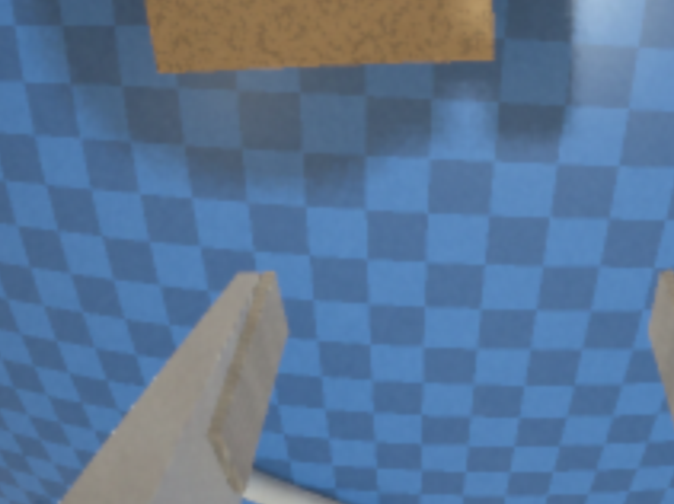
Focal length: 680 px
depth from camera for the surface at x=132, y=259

222 millimetres

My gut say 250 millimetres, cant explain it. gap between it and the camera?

222 millimetres

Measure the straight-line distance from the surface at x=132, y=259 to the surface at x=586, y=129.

149 millimetres

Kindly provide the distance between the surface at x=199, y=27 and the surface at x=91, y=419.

197 millimetres

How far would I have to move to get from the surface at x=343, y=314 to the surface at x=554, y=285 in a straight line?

67 millimetres

